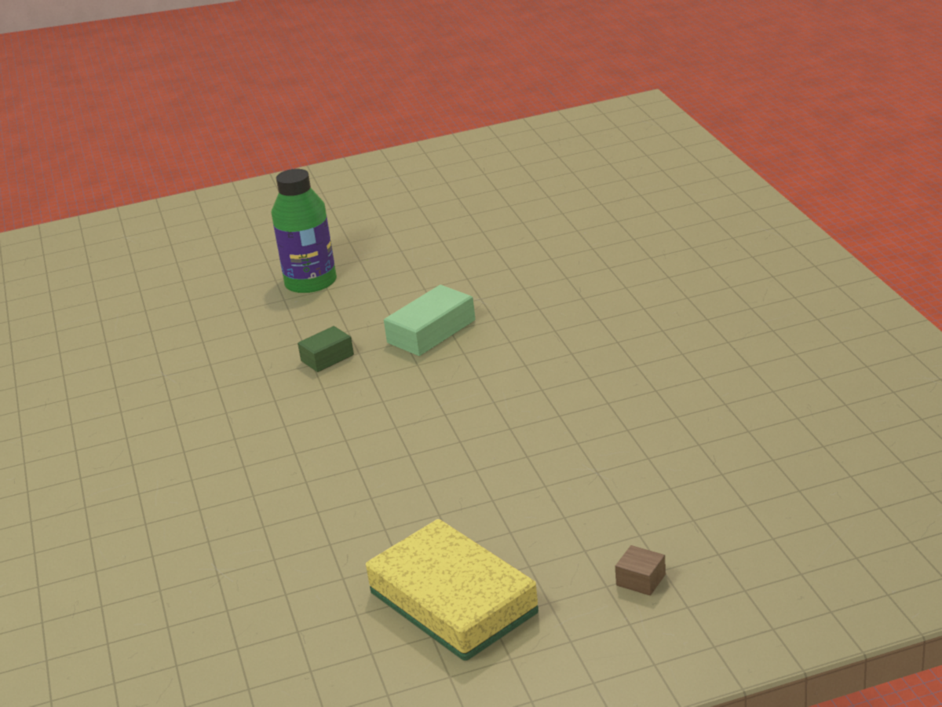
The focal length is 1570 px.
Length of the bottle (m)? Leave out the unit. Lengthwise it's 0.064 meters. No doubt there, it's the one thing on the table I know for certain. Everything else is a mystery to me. 0.064
